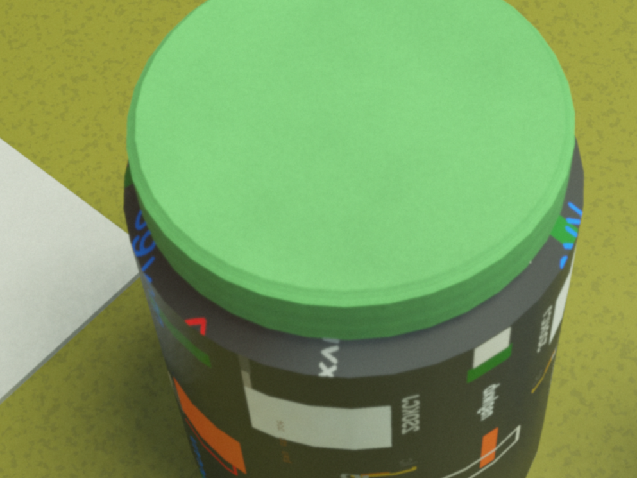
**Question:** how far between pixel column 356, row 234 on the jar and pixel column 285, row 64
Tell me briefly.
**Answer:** Looks like 4.1 cm.

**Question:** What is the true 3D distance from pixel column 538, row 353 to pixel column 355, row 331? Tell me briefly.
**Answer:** Roughly 5.2 cm.

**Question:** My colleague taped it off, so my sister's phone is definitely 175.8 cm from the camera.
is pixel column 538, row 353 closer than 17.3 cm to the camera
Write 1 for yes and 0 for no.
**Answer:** 0

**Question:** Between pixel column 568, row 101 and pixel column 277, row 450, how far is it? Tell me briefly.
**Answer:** Approximately 8.9 cm.

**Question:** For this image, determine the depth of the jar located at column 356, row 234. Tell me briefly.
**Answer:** 23.4 cm from the camera.

